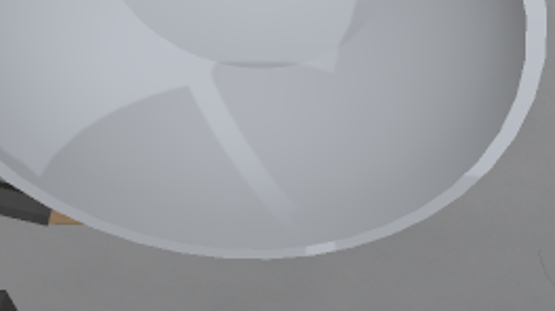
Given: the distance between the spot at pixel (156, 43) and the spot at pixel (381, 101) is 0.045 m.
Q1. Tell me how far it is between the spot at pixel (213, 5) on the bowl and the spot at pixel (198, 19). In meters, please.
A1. 0.005 m

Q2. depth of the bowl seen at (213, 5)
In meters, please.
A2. 0.154 m

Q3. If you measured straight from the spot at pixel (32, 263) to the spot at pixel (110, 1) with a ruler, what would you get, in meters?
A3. 0.097 m

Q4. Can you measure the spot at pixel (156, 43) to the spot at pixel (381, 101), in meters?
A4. 0.045 m

